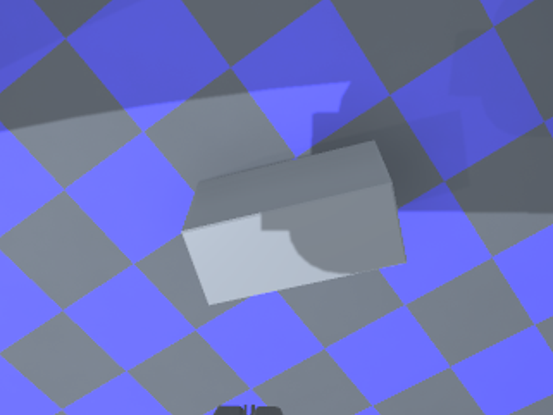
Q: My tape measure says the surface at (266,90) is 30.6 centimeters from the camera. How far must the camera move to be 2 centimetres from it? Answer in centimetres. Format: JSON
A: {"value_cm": 28.6}
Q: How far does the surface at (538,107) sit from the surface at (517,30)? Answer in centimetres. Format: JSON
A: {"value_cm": 4.3}
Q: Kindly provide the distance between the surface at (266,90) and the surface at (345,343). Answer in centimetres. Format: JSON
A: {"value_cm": 17}
